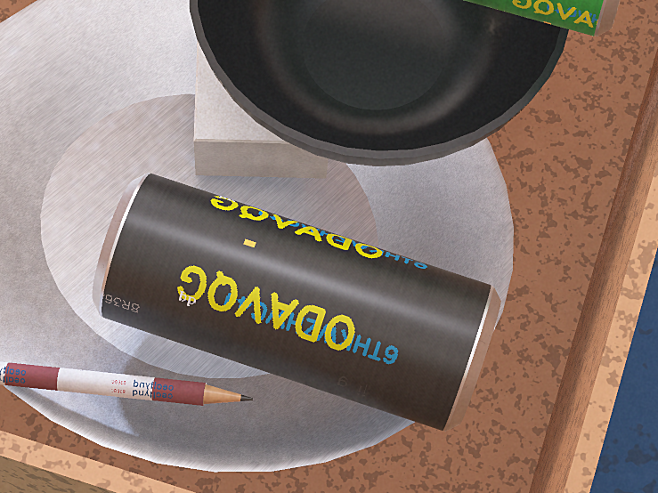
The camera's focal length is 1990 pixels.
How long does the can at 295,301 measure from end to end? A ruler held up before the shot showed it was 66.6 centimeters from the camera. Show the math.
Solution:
Distance from the camera ≈ 66.6 cm (your figure)
Edge pixels: (105, 237), (482, 363)
Size in the image = √((482 − 105)² + (363 − 237)²) = 397 px
True size = distance from the camera × size in the image / focal length = 66.6 × 397 / 1990 = 13.3 cm
